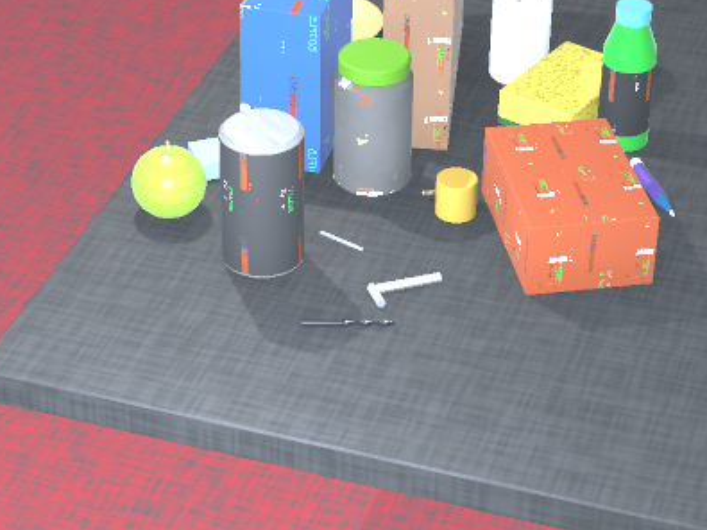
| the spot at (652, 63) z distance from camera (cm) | 189 |
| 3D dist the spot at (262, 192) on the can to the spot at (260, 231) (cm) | 4 |
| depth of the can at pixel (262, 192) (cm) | 171 |
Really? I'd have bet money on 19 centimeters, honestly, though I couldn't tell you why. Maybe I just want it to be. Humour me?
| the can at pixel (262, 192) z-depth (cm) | 171 |
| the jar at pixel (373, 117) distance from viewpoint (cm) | 181 |
